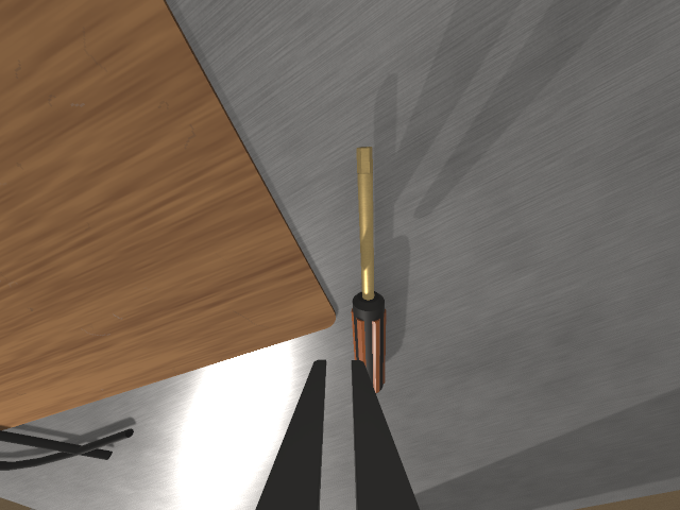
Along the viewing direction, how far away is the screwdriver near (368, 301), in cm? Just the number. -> 12.8
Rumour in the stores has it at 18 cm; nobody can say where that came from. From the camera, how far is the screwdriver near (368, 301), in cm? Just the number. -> 12.8
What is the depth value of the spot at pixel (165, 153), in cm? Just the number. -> 10.5
